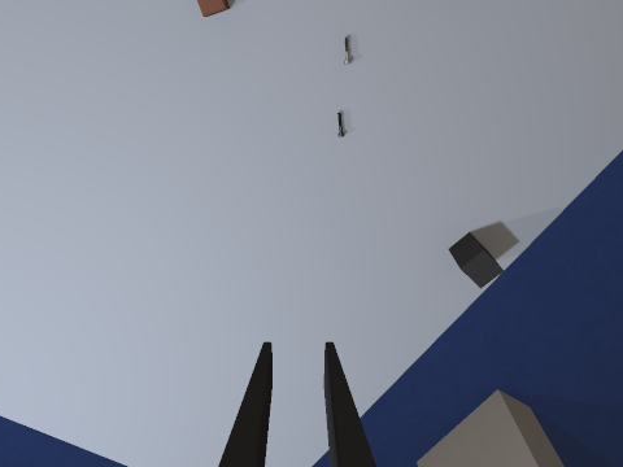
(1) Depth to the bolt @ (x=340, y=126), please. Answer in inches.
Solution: Its depth is about 14.4 inches.
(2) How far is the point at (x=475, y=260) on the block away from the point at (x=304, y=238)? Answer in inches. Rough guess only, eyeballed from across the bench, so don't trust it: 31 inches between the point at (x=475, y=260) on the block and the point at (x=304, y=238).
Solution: Approximately 6 inches.
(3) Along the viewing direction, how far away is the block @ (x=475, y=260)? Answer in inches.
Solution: Approximately 15.1 inches.
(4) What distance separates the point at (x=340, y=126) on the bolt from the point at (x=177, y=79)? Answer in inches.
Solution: approx 5.3 inches
